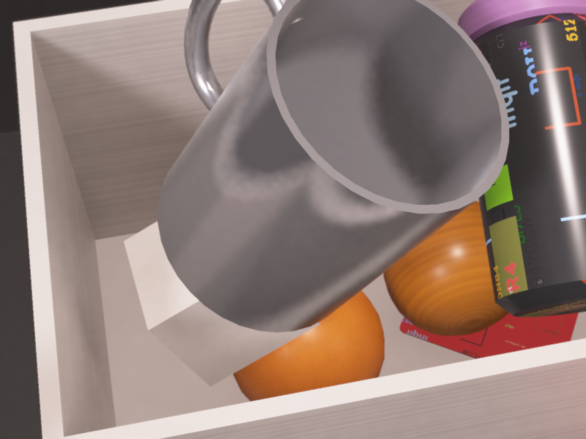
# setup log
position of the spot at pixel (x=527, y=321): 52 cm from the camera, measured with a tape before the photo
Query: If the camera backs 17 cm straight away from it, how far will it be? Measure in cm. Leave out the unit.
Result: 69
